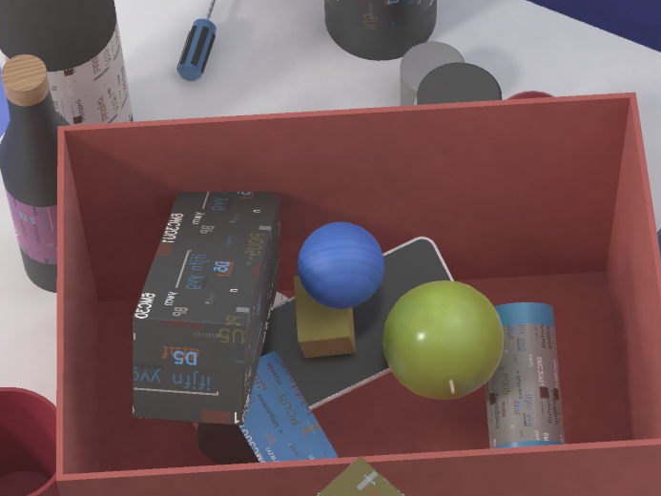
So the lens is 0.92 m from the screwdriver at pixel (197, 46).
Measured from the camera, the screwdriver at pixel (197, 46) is 0.92 m away.
